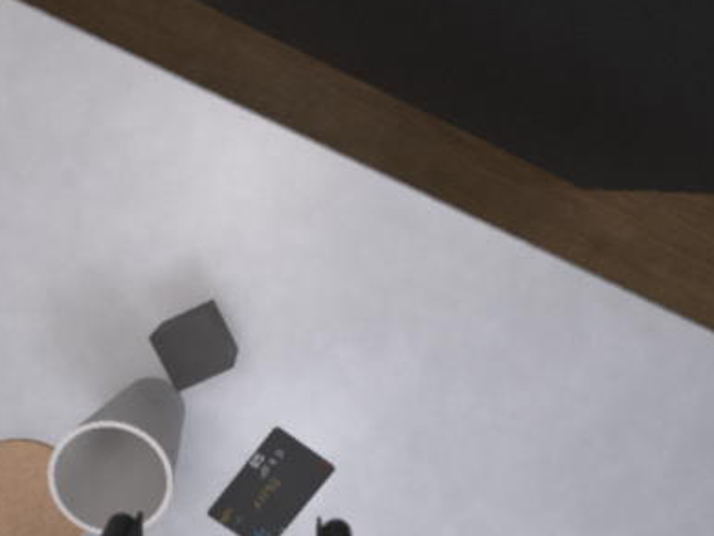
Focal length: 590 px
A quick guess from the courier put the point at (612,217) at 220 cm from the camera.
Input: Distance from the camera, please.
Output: 124.8 cm
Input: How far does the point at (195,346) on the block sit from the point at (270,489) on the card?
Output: 13.1 cm
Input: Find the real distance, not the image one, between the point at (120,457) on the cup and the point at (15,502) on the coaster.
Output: 10.5 cm
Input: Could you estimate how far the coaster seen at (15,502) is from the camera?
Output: 38.2 cm
